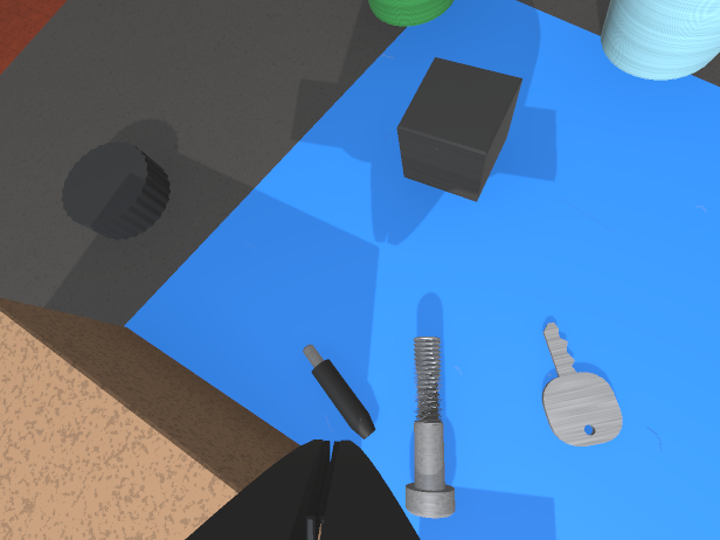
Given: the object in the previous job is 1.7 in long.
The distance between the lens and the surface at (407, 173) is 7.6 in.
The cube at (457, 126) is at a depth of 6.2 in.
